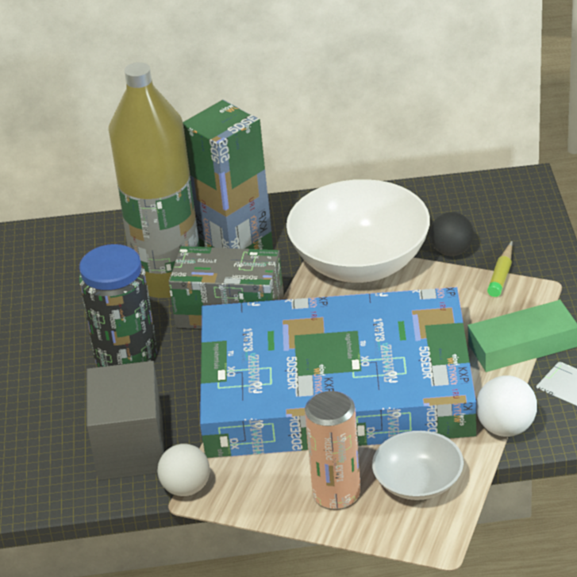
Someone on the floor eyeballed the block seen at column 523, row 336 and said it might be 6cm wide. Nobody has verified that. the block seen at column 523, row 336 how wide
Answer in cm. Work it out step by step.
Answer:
Distance ≈ 210.3 cm
Endpoints: (517, 311), (530, 359)
Size in pixels = √((530 − 517)² + (359 − 311)²) = 50 px
Focal length ≈ 1750 px
Physical size = distance × size in pixels / focal length = 210.3 × 50 / 1750 = 6.0 cm
